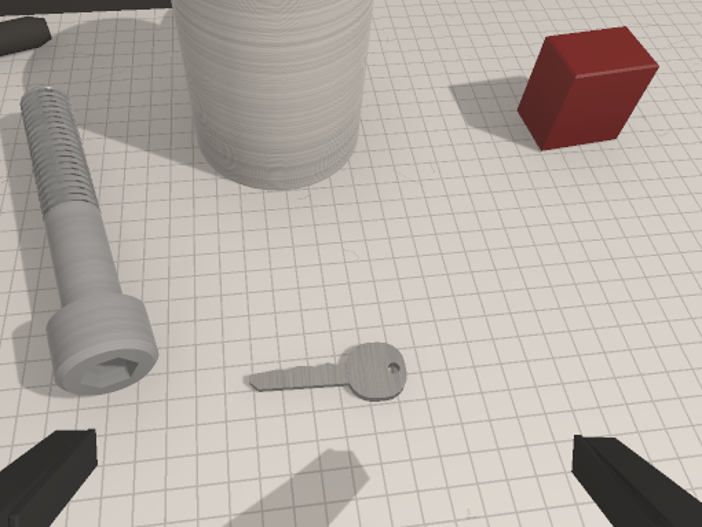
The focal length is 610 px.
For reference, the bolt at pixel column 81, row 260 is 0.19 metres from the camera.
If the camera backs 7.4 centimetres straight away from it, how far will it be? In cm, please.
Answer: 26.4
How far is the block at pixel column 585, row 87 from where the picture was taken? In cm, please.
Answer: 23.8
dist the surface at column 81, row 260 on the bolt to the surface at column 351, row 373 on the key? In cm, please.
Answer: 9.4
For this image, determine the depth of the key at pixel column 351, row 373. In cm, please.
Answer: 19.9
